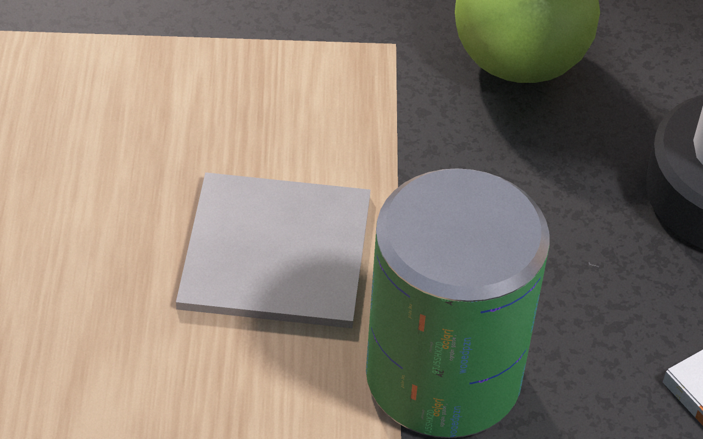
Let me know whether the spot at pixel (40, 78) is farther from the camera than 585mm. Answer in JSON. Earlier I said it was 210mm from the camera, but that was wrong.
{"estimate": true}
